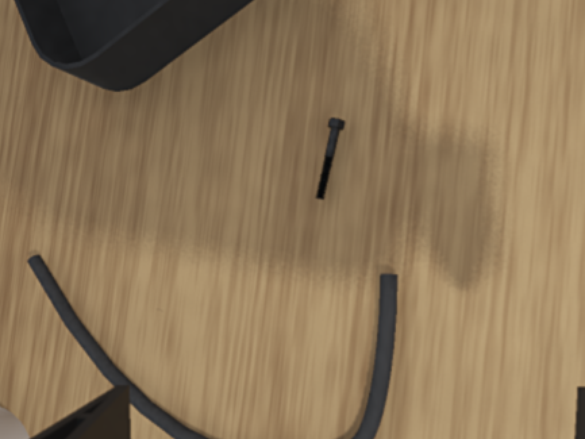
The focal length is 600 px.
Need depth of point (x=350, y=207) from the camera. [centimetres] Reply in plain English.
About 24 centimeters from the camera.
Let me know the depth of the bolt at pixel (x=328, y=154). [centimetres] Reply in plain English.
Roughly 24 centimeters from the viewpoint.
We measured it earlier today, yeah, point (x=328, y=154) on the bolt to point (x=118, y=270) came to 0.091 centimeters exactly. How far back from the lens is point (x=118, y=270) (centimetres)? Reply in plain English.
Maybe 28.2 centimeters.
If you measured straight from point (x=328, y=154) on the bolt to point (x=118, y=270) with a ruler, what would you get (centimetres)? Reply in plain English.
Roughly 11.6 centimeters. The 0.091 centimeters figure must have the wrong number or unit.
